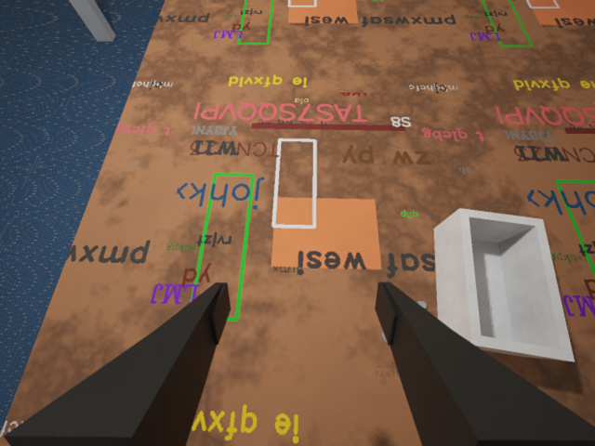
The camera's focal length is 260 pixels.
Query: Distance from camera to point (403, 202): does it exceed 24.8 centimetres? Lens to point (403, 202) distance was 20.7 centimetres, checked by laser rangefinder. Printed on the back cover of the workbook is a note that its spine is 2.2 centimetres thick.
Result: Nope.
